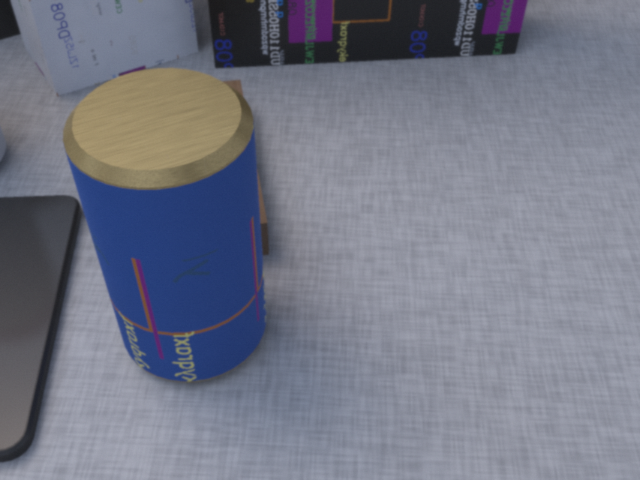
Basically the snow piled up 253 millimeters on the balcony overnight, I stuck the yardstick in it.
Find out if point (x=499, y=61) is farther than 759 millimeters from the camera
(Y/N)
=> N
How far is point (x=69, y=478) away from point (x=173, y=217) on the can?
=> Measured in 3D, the distance from point (x=173, y=217) on the can to point (x=69, y=478) is 122 millimeters.
